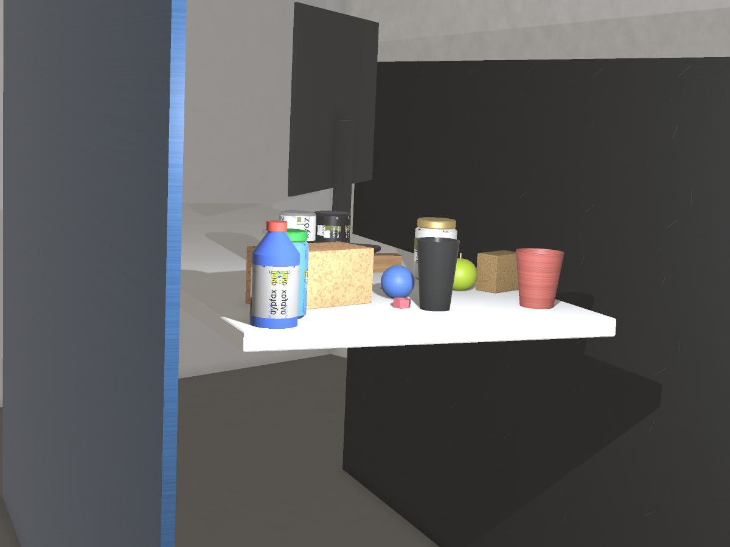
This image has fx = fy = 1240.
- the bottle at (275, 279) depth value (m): 1.77
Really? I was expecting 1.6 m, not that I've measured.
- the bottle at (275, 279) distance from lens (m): 1.77
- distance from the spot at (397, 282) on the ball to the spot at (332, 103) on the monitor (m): 0.63
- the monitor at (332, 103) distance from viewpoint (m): 2.55
